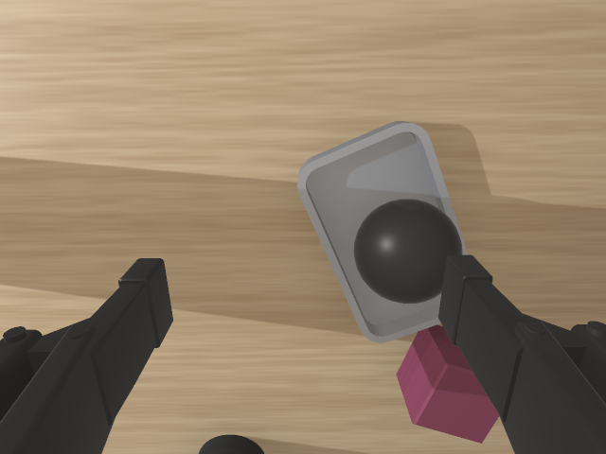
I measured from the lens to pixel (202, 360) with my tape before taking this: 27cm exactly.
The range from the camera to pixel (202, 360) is 27cm.
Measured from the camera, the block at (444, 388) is 22cm away.
